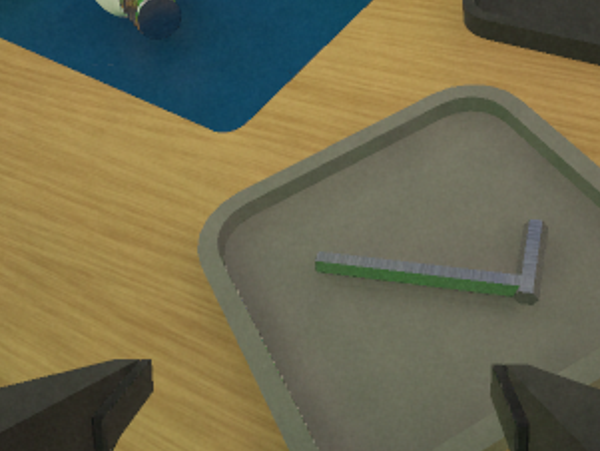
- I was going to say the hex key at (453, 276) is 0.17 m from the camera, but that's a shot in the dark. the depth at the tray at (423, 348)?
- 0.234 m.
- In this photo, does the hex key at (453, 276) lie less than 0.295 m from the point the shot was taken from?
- Yes.
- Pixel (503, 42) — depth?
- 0.327 m.
